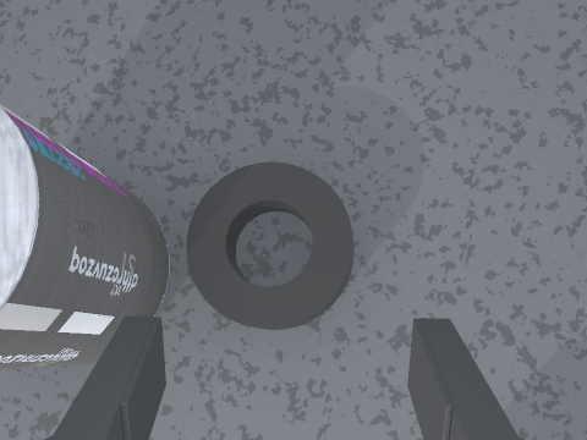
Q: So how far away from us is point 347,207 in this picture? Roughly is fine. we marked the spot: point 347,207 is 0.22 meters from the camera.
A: 0.22 meters.
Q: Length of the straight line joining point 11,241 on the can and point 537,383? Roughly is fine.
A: About 0.16 meters.
